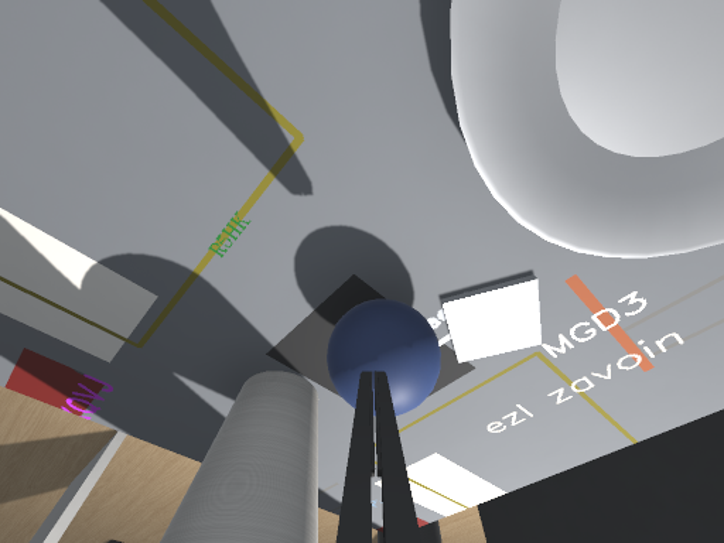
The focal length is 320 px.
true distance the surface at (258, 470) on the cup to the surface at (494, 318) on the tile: 15.9 centimeters
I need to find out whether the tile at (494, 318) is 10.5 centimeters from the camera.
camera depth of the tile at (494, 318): 19.6 centimeters
